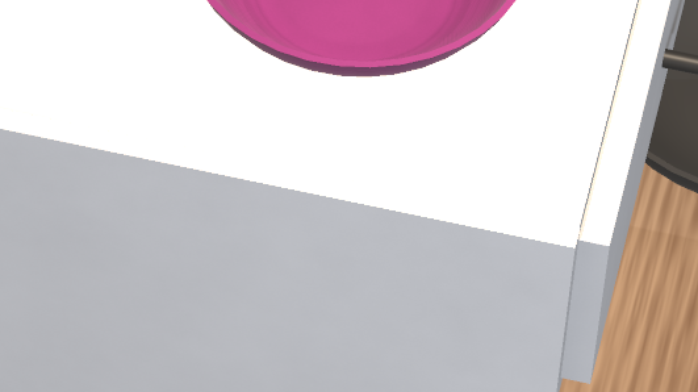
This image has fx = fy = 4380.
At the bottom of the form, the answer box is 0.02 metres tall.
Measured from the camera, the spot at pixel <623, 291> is 1.89 metres away.
